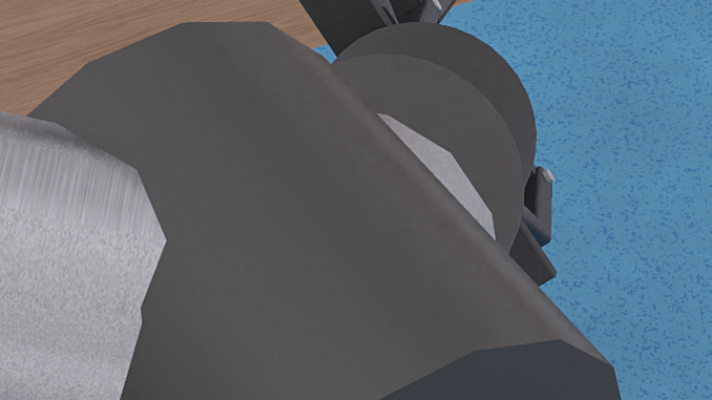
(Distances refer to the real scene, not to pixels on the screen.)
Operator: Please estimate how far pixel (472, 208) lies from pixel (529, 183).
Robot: around 200 mm
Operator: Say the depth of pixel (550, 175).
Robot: around 773 mm
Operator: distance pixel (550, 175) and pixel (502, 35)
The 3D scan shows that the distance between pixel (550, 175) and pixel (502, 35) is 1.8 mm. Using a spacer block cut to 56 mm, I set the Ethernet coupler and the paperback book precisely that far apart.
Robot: That 1.8 mm doesn't fit this picture. I'd estimate 277 mm.
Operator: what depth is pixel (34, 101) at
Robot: around 2163 mm
